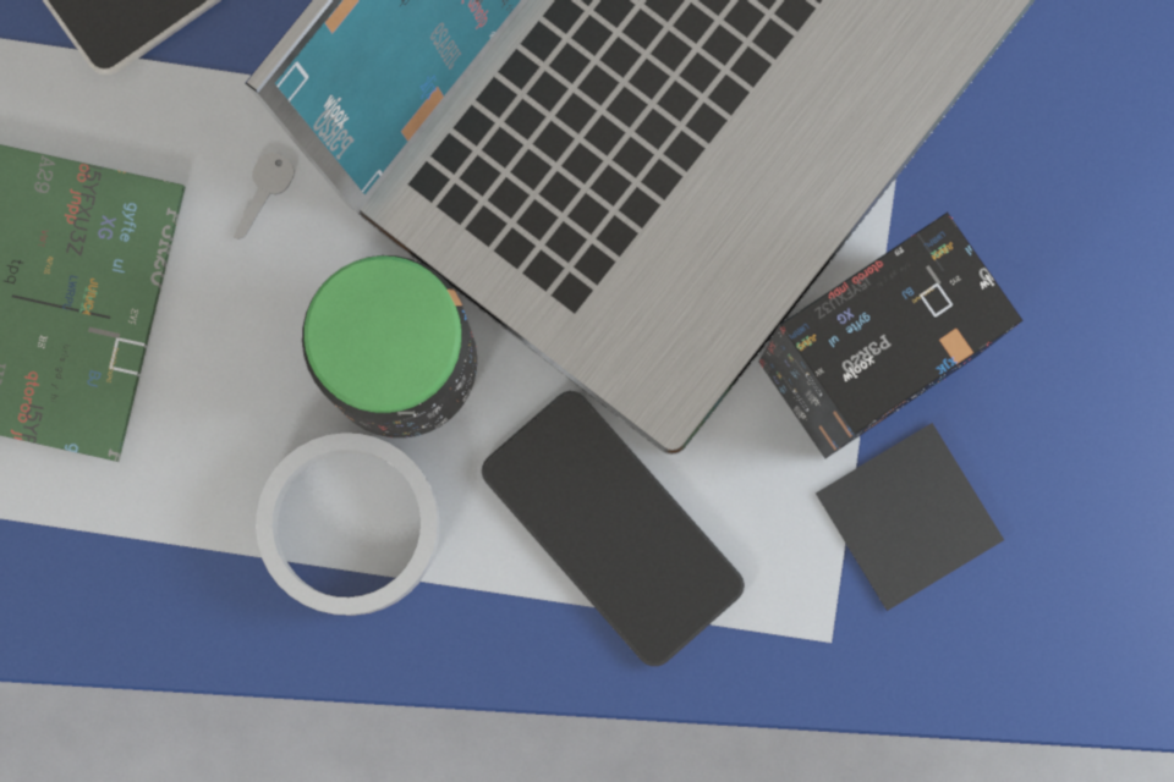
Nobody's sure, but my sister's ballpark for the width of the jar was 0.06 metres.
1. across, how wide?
0.08 metres.
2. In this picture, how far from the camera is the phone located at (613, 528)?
1.36 metres.
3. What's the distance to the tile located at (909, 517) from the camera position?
1.36 metres.
